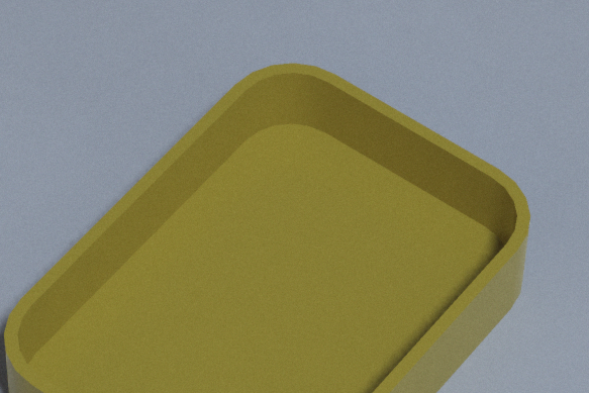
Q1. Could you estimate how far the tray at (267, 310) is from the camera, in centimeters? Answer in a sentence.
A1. The camera sees the tray at (267, 310) at a depth of 62.3 cm.

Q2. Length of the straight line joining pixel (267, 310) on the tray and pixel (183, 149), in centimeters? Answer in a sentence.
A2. Going straight from pixel (267, 310) on the tray to pixel (183, 149) covers 3.4 cm.

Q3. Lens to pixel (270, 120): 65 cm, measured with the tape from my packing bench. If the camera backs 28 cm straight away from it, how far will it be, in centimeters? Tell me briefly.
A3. That comes to 93 cm.

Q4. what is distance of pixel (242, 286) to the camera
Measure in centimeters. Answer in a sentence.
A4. Seen from the camera, pixel (242, 286) lies at a depth of 62.8 cm.

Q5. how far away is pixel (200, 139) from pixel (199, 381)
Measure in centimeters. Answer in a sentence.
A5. Measured in 3D, the distance from pixel (199, 381) to pixel (200, 139) is 4.7 cm.

